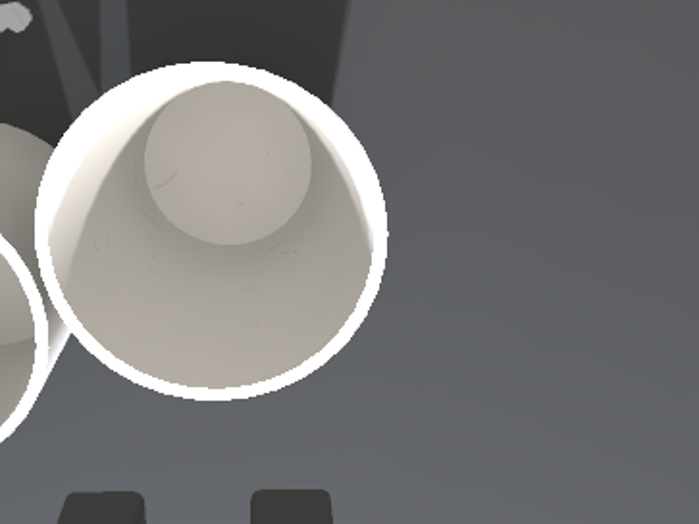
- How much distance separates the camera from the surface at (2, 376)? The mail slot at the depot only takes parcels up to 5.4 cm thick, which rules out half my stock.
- 29.1 cm.
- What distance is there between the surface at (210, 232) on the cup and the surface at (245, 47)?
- 5.7 cm.
